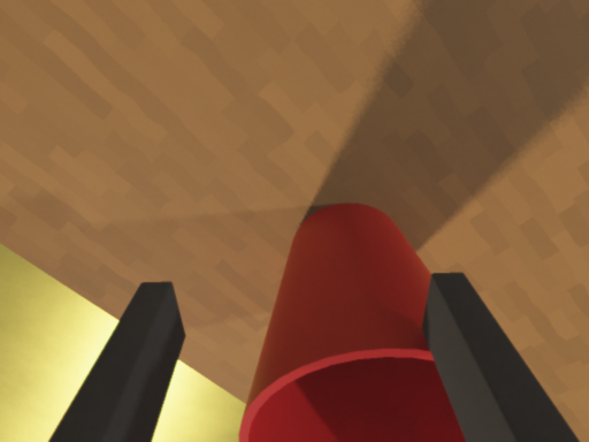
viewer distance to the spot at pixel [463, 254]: 207 millimeters
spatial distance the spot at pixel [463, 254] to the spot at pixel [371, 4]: 134 millimeters
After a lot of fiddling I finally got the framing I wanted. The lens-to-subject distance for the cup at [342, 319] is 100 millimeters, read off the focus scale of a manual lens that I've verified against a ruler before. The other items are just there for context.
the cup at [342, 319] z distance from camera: 100 millimeters
